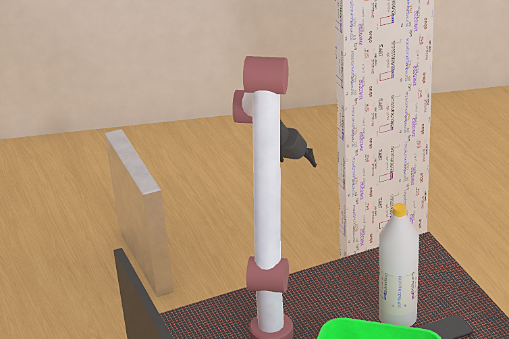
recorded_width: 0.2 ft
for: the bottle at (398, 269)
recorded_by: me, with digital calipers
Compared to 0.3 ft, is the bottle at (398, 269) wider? No
